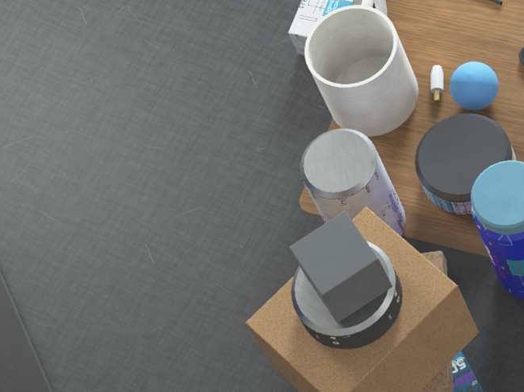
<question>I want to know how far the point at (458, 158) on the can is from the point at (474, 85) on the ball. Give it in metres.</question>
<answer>0.07 m</answer>
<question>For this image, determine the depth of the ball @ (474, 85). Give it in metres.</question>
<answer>2.29 m</answer>
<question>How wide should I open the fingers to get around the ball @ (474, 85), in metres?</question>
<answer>0.04 m</answer>
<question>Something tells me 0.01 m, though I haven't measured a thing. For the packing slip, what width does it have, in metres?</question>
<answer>0.04 m</answer>
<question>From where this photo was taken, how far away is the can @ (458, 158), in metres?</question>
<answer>2.26 m</answer>
